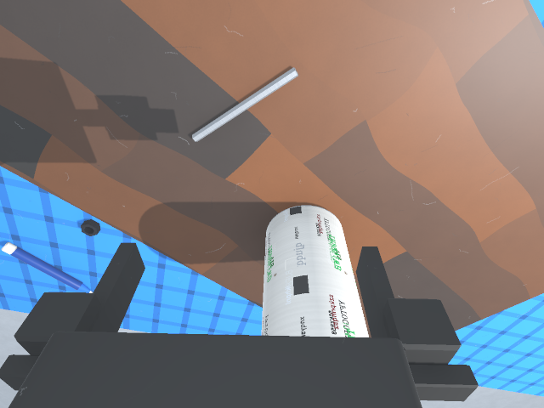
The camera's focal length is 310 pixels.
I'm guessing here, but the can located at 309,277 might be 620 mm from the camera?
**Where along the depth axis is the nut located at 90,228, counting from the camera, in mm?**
277

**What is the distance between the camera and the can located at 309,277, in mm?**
194

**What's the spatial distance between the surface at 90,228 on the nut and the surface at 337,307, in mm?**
223

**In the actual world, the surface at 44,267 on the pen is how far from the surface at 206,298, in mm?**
158

